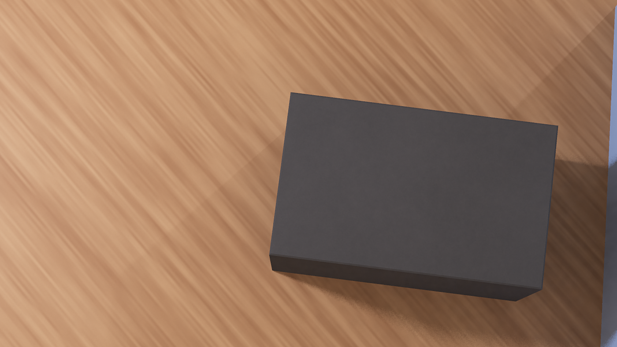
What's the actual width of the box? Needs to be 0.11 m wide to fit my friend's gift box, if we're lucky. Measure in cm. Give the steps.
Depth: about 67.1 cm
Opposite edges: (279, 181), (549, 215)
Span in pixels = sqrt((549 - 279)^2 + (215 - 181)^2) = 272 px
Focal length: about 1340 px
Real span = depth * span in pixels / focal length = 67.1 * 272 / 1340 = 13.6 cm
